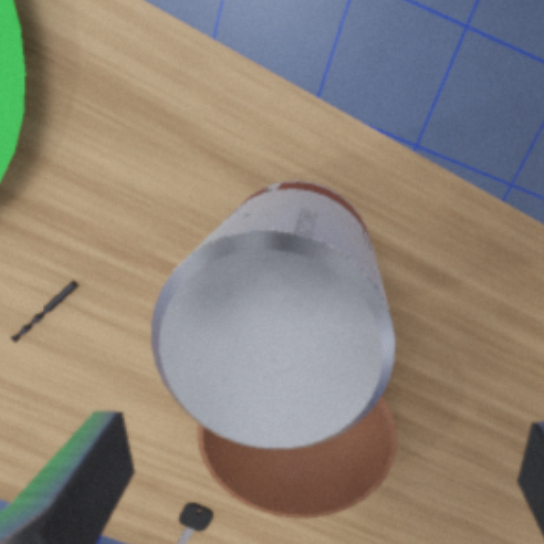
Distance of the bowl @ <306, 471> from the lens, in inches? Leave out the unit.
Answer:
10.7
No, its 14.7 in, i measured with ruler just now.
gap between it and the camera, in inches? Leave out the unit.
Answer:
14.7
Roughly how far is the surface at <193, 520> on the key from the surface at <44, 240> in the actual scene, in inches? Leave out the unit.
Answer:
10.4
